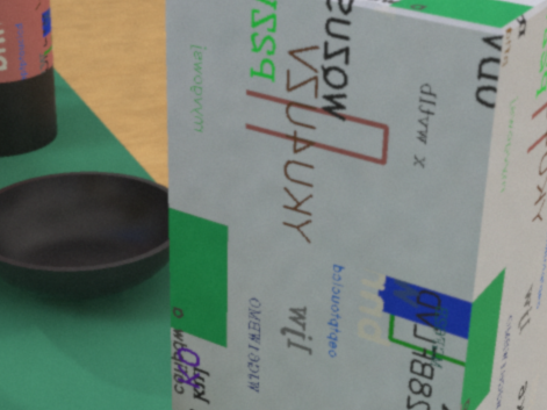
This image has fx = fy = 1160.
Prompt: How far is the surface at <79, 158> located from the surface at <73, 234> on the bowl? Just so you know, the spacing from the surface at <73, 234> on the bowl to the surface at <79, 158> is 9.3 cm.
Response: 9.3 cm.

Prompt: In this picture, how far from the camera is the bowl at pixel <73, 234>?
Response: Approx. 50.9 cm.

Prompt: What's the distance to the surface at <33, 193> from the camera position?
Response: Approx. 50.8 cm.

